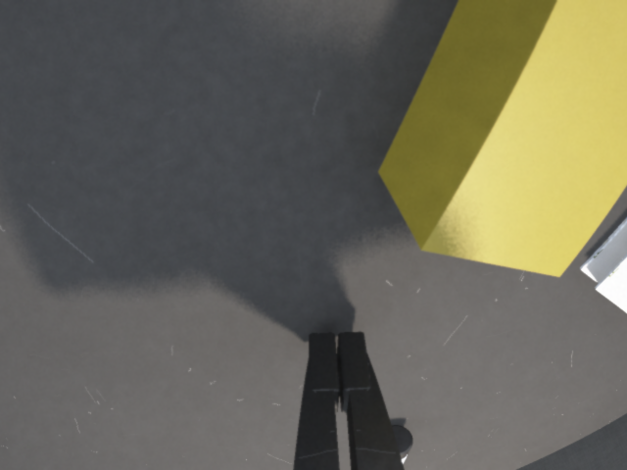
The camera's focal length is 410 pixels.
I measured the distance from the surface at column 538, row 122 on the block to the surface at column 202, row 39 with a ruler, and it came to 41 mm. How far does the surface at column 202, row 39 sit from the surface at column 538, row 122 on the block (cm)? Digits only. 4.1
